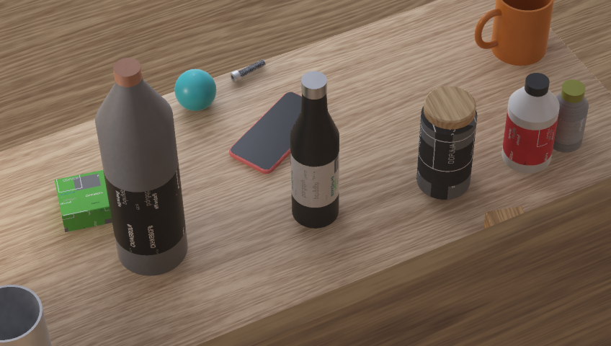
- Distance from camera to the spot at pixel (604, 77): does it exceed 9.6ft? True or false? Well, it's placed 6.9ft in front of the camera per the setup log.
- false
